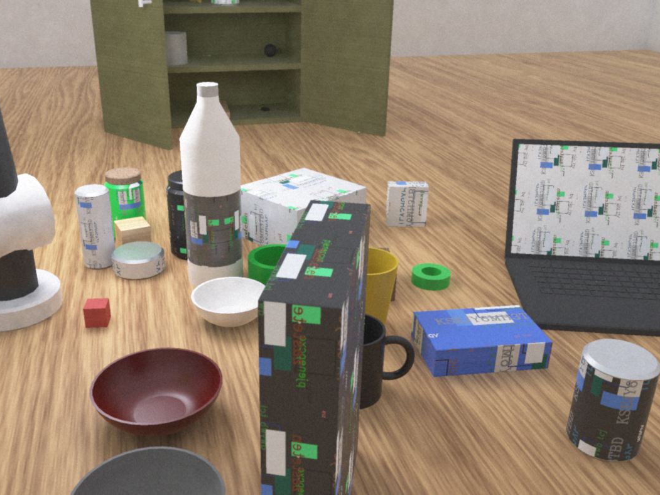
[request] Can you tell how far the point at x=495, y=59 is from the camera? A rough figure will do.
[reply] approximately 3.37 meters
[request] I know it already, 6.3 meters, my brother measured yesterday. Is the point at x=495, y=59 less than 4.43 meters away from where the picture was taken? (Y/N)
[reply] N
